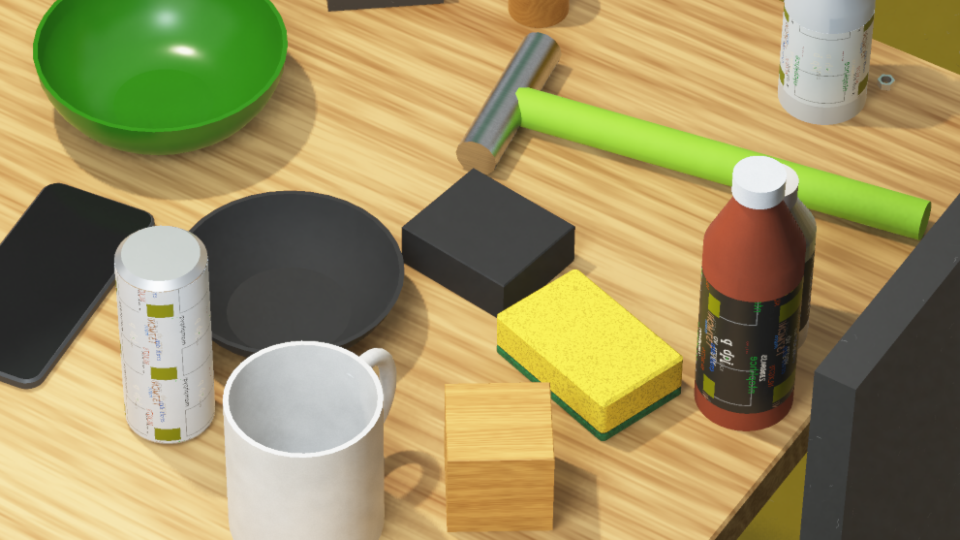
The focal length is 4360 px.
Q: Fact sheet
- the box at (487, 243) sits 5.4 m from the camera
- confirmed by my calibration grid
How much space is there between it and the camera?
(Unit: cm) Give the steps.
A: Distance from the camera: about 540.0 cm (as stated)
There's nothing to calculate: the depth is 540.0 cm.
